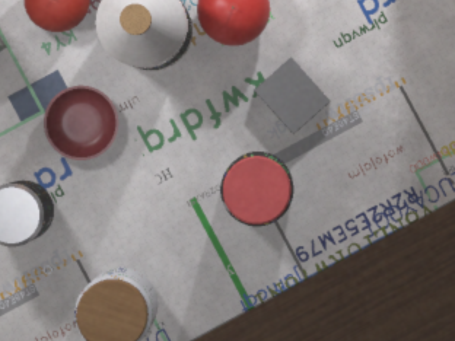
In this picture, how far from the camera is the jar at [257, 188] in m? 2.42 metres
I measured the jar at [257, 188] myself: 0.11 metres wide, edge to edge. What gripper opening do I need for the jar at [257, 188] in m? 0.11 metres
